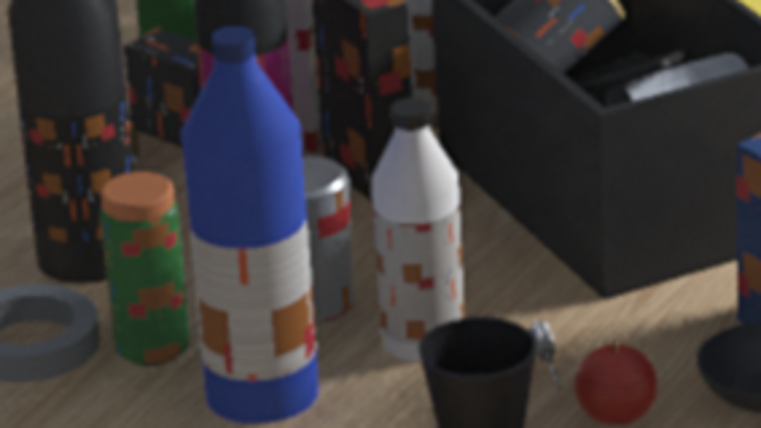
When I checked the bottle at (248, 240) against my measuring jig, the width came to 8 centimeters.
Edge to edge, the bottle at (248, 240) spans 8 centimeters.
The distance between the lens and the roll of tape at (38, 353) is 260 centimeters.
